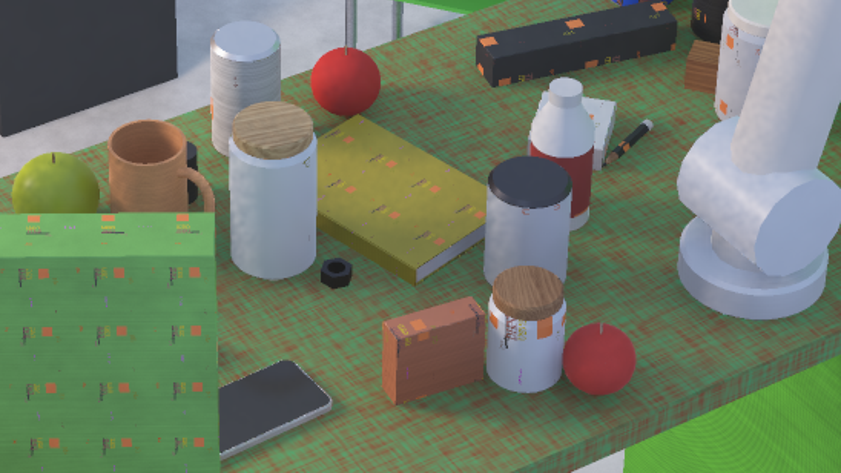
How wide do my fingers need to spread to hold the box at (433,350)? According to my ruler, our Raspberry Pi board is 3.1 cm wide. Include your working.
Distance from the camera ≈ 242.0 cm
Edges: (382, 365), (484, 335)
Size in the image = √((484 - 382)² + (365 - 335)²) = 106 px
Focal length ≈ 2860 px
Actual size = distance from the camera × size in the image / focal length = 242.0 × 106 / 2860 = 9.0 cm
